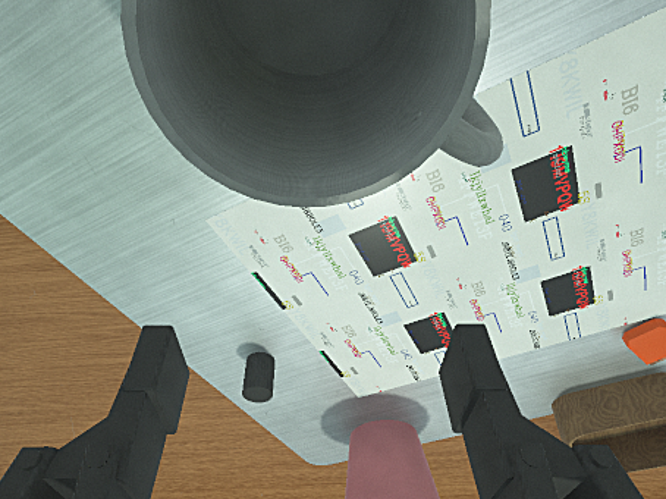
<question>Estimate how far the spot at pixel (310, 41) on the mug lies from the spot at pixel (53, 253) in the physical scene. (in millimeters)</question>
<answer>About 193 millimeters</answer>
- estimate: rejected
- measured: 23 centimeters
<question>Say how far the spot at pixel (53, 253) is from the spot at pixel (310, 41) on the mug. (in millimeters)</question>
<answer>230 millimeters</answer>
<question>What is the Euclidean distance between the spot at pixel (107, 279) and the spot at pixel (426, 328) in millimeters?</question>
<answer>About 254 millimeters</answer>
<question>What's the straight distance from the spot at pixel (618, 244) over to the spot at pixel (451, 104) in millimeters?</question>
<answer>About 254 millimeters</answer>
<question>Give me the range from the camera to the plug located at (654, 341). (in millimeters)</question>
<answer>About 374 millimeters</answer>
